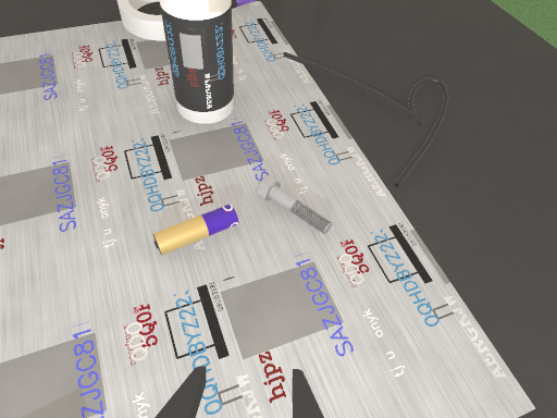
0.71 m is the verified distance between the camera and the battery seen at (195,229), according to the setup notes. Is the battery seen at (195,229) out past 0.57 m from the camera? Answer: Yes
